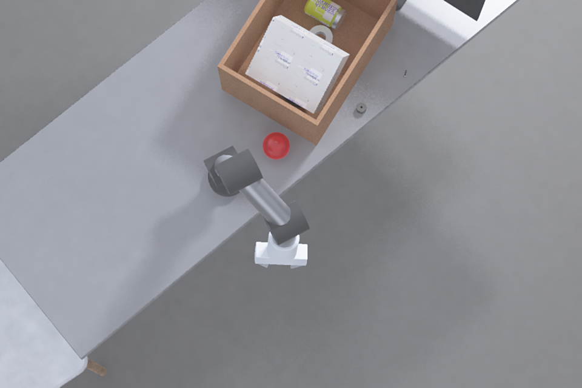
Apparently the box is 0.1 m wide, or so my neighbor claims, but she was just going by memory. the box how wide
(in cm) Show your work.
Distance ≈ 363.1 cm
Edges: (260, 43), (334, 85)
Size in the image = √((334 - 260)² + (85 - 43)²) = 85 px
Focal length ≈ 1410 px
True size = distance · size in the image / focal length = 363.1 · 85 / 1410 = 21.9 cm
